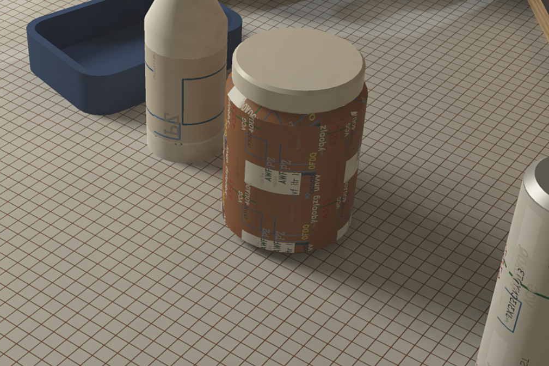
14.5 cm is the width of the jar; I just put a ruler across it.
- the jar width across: 14.5 cm
